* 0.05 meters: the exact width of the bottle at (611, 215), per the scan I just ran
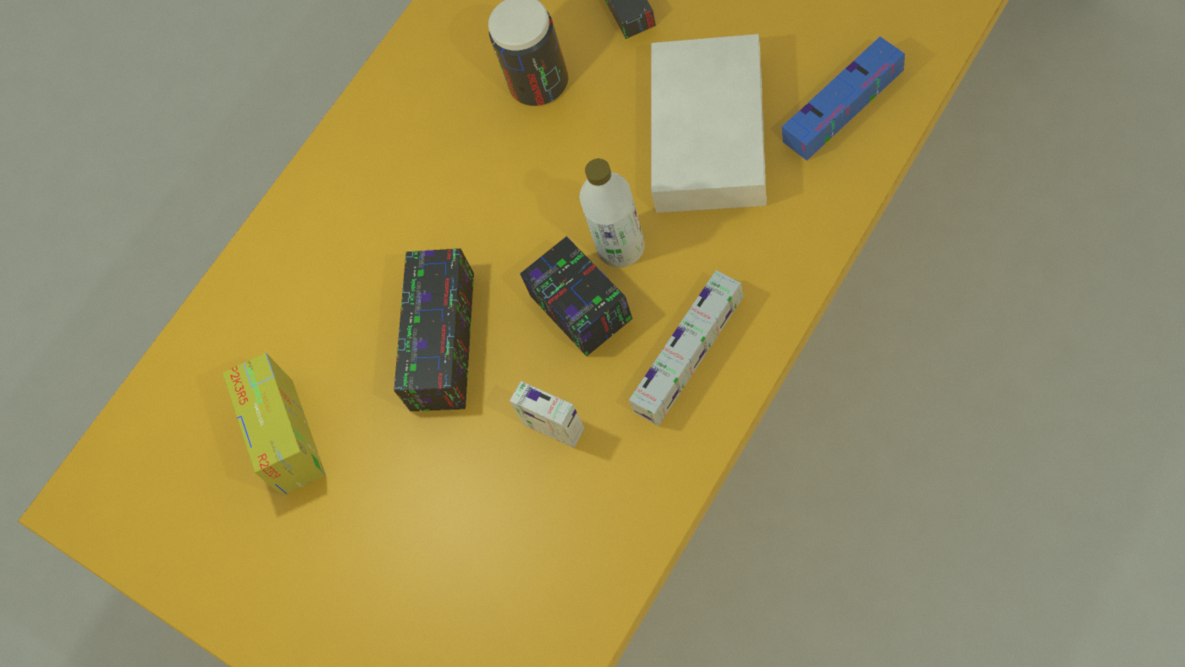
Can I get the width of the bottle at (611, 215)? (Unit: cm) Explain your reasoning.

True span = 5.0 cm (your figure)
No estimate is needed, so the answer is 5.0 cm.
